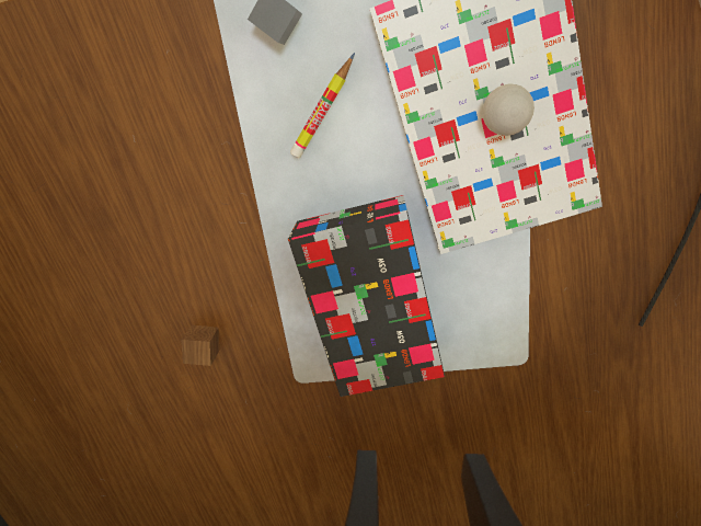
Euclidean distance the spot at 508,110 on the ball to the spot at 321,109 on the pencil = 155 millimetres
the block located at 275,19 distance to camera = 359 millimetres
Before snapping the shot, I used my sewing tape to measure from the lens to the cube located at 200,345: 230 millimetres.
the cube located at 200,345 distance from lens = 230 millimetres
